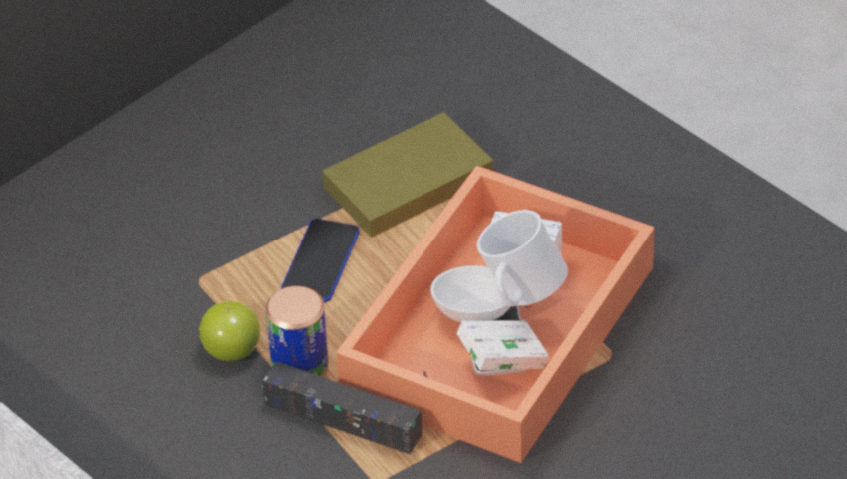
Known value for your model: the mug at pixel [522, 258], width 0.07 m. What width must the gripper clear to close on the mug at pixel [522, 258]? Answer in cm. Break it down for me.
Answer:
True size = 7.0 cm, as given
No estimate is needed, so the answer is 7.0 cm.
